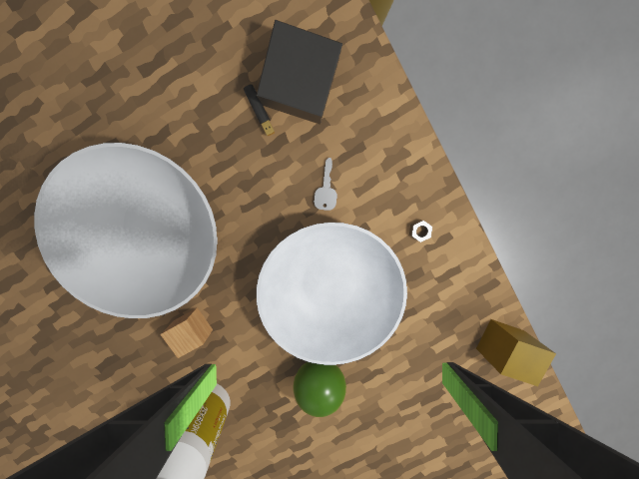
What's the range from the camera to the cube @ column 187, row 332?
Maybe 30.6 centimeters.
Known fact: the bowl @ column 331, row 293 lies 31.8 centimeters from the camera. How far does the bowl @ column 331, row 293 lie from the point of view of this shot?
It's 31.8 centimeters away.
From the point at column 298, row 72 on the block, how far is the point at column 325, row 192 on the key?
10.6 centimeters
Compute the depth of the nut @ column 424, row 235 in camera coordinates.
The depth is 30.6 centimeters.
